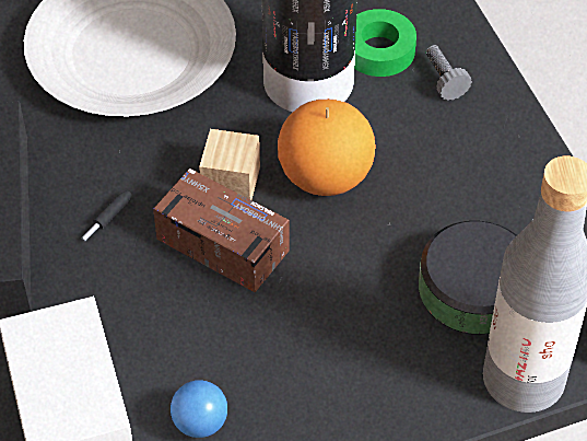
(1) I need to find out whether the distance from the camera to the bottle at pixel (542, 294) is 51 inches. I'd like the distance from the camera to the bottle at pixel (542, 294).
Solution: 38.5 inches.
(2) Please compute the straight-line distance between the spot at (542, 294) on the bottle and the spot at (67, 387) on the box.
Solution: 12.4 inches.
